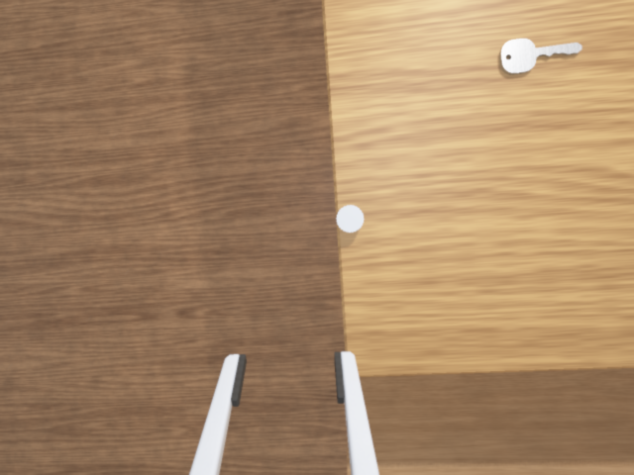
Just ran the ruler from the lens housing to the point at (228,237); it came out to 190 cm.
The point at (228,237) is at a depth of 190 cm.
